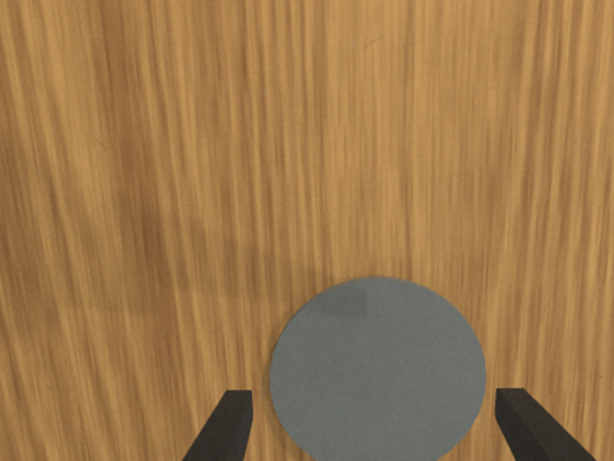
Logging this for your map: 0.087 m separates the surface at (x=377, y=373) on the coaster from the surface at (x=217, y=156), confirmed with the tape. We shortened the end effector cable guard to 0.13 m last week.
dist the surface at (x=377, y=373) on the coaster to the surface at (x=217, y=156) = 0.087 m
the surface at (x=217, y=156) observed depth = 0.145 m
